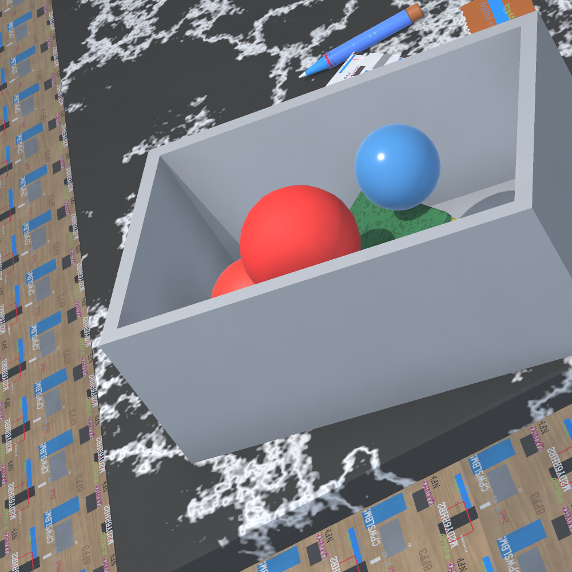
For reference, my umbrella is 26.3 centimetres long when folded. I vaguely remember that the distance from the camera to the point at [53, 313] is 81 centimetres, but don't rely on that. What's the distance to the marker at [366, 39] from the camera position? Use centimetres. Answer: 159.3 centimetres
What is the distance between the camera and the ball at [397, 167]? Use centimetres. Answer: 126.8 centimetres
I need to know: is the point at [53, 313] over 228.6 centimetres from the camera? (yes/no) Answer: Yes
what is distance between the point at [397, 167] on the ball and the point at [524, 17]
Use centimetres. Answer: 13.3 centimetres
